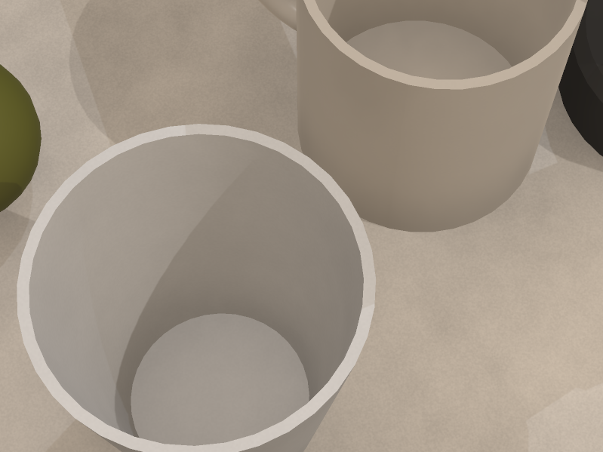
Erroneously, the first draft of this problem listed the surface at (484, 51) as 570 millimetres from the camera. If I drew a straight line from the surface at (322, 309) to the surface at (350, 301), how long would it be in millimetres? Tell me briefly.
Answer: I'd say 36 millimetres.
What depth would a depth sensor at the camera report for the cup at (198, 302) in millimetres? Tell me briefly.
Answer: 423 millimetres or so.
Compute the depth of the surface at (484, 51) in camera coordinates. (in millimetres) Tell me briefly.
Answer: The depth is 470 millimetres.
